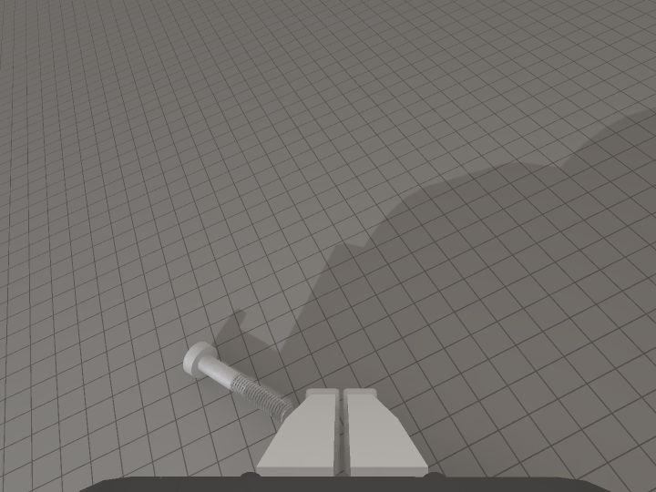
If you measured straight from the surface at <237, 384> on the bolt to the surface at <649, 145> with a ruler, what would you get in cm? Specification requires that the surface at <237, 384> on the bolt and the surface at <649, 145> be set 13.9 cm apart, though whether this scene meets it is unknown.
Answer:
around 17.5 cm
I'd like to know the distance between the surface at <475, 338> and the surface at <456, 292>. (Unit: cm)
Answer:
around 1.8 cm
